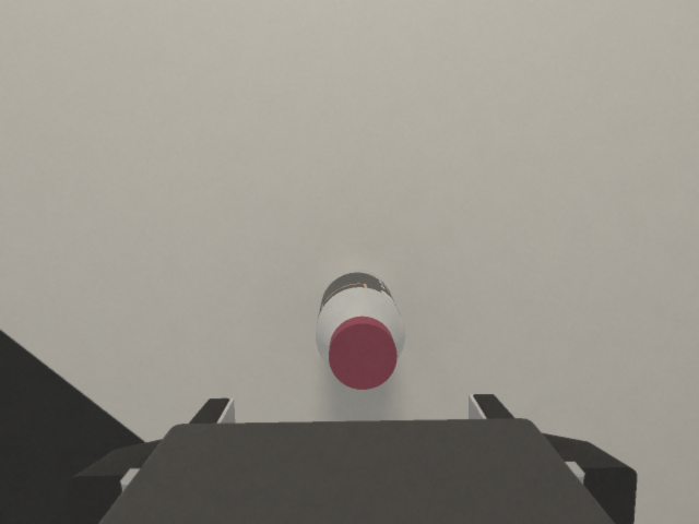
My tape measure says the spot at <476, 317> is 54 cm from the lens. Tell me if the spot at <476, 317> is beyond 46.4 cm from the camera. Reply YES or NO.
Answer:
YES
